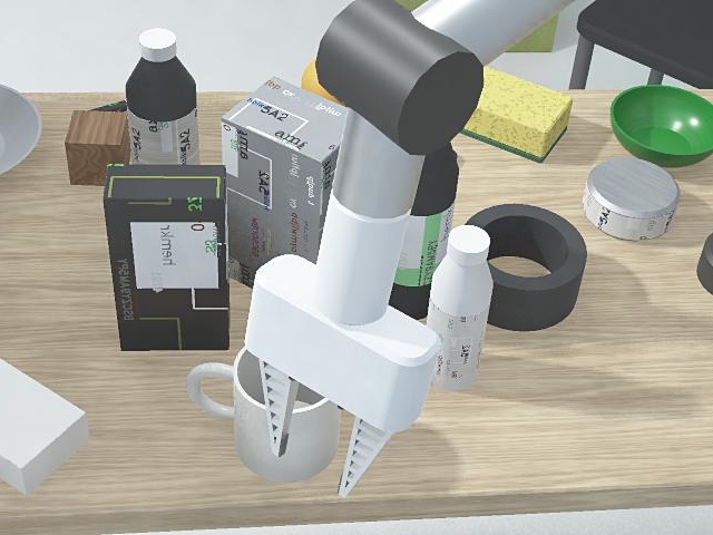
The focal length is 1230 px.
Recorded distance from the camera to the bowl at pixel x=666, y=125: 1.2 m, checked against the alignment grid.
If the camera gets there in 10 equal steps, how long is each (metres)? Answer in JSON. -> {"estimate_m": 0.12}
